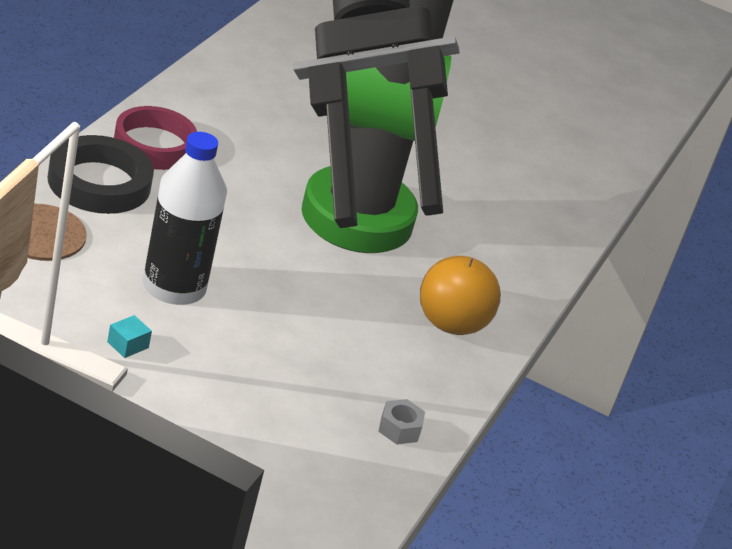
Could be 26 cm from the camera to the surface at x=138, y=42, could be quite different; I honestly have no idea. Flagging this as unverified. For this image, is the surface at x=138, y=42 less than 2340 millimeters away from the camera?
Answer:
No
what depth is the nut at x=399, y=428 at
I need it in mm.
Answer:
Estimated at 1606 millimeters.
